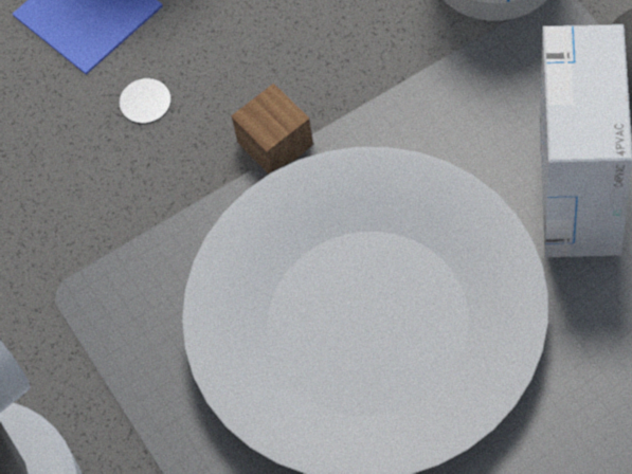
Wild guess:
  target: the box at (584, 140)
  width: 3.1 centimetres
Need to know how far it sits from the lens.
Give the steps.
Real size: about 3.8 cm
Edges: (540, 142), (630, 139)
Size in pixels = sqrt((630 - 540)^2 + (142 - 139)^2) = 90 px
Focal length: about 2010 px
Depth = focal length * real size / size in pixels = 2010 * 3.8 / 90 = 84.9 cm
